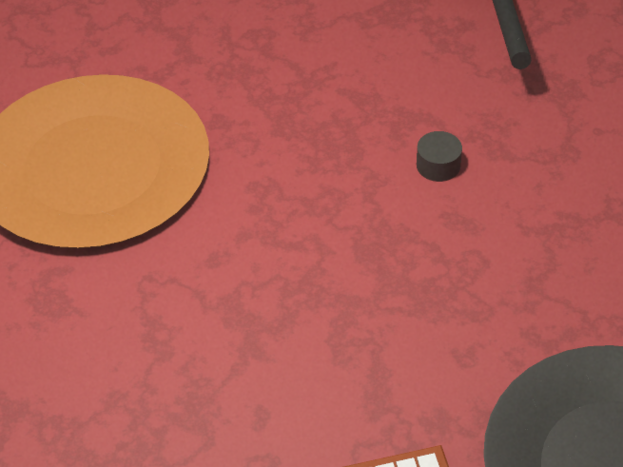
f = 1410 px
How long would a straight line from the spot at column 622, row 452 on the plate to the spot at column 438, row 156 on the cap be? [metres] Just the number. 0.37
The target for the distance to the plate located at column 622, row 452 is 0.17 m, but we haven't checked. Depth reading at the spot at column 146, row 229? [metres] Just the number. 1.42
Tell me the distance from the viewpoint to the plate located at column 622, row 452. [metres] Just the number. 1.26
